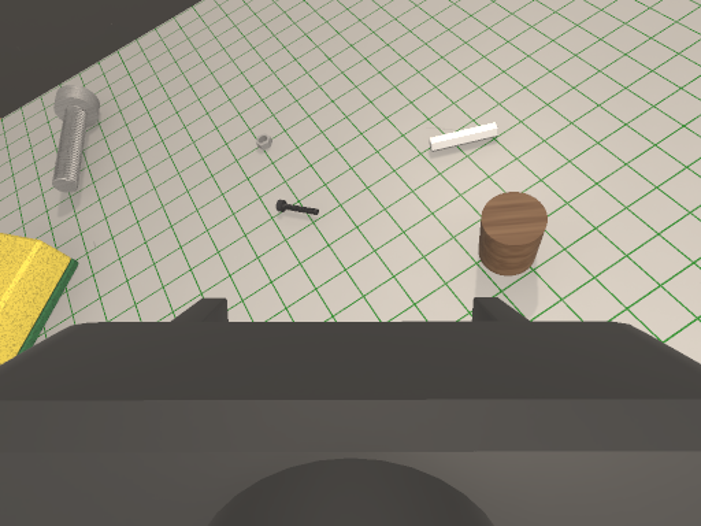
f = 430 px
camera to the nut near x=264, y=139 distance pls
30.7 centimeters
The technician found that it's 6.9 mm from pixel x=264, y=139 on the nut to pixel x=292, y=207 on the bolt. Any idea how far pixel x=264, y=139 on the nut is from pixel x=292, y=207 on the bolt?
6.9 mm can't be right. It looks like about 6.9 centimeters.
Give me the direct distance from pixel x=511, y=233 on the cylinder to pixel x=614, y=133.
11 centimeters
